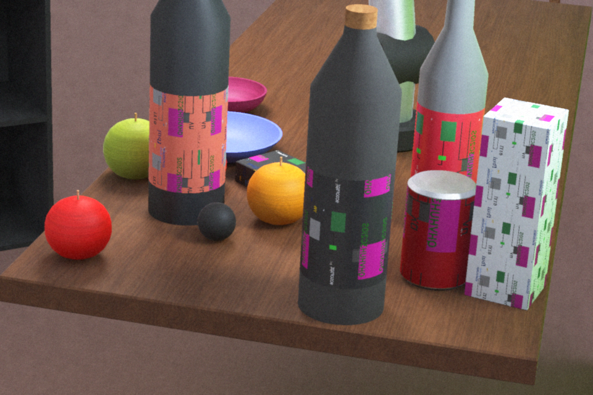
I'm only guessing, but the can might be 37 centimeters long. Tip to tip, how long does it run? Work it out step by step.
Depth ≈ 148.6 cm
Edge pixels: (431, 289), (443, 170)
Span in pixels = sqrt((443 - 431)^2 + (289 - 170)^2) = 120 px
Focal length ≈ 1420 px
Physical span = depth * span in pixels / focal length = 148.6 * 120 / 1420 = 12.6 cm
